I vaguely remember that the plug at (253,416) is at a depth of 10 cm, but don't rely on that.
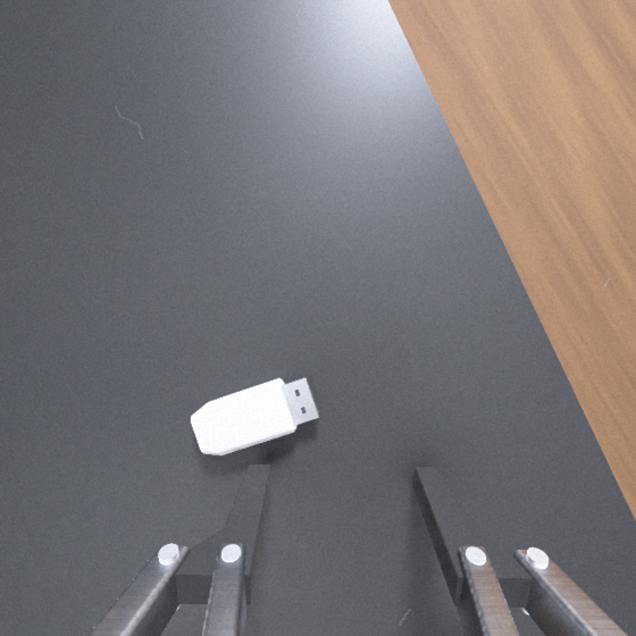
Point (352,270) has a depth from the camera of 13 cm.
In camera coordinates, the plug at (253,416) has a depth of 12.3 cm.
